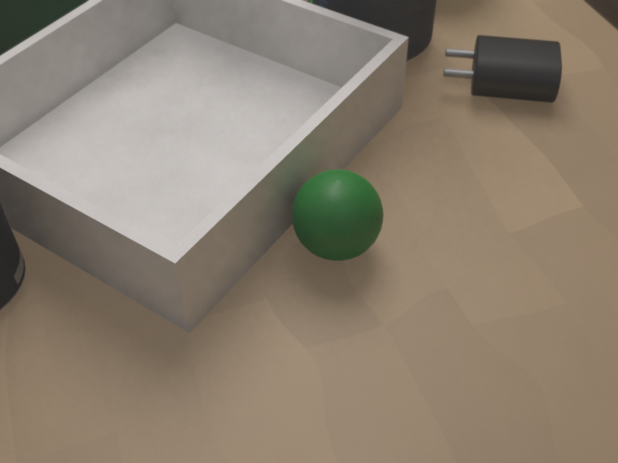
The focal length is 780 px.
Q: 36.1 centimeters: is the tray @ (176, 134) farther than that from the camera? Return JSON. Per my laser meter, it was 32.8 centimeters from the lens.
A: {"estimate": false}
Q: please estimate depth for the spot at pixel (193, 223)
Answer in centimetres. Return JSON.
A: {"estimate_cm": 29.3}
